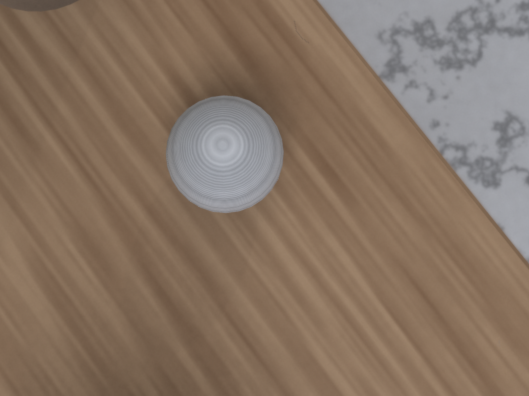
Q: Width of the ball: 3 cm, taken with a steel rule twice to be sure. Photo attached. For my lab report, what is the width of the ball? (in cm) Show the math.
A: Actual size = 3.0 cm, as given
Answer: 3.0 cm
